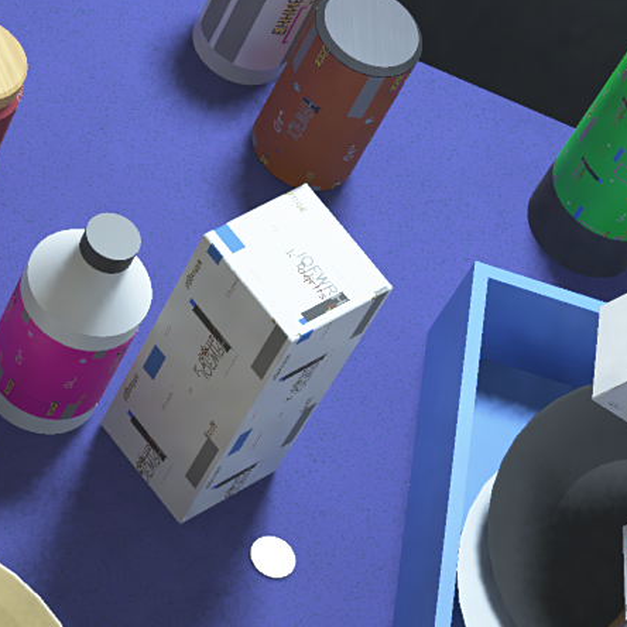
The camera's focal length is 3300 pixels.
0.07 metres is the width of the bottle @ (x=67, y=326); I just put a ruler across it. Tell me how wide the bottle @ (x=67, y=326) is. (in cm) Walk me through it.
Actual size = 7.0 cm, as given
So the width is 7.0 cm.
